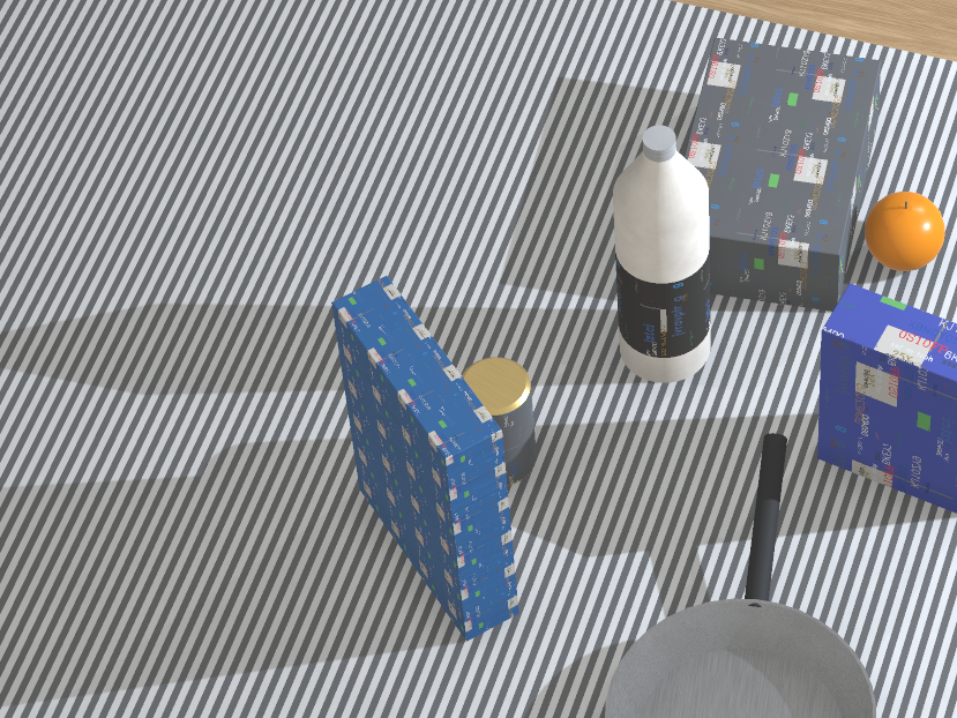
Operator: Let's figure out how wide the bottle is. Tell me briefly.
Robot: It measures about 0.09 meters.
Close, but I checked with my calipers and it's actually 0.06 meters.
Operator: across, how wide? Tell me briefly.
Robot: 0.06 meters
